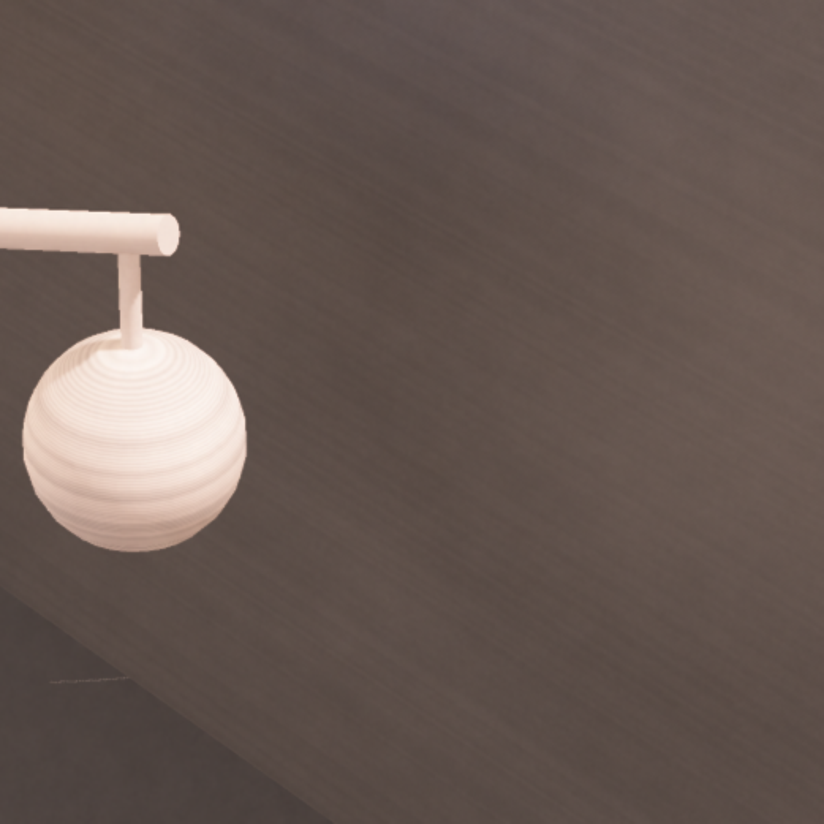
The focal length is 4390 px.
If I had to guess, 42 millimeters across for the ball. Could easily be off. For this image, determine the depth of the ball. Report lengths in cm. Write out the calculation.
Physical size ≈ 3.9 cm
Endpoints: (24, 440), (244, 440)
Apparent size = 244 - 24 = 220 px
Distance = focal length · physical size / apparent size = 4390 · 3.9 / 220 = 77.8 cm
